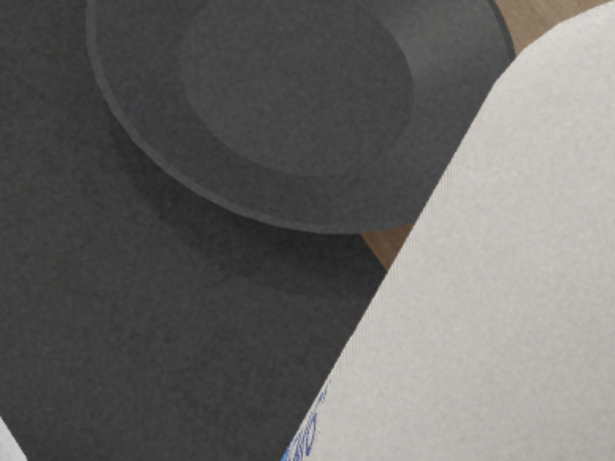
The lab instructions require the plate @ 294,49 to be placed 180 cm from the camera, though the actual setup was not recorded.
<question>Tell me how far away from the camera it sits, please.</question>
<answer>Around 45.9 cm.</answer>
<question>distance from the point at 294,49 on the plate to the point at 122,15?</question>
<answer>Around 6.1 cm.</answer>
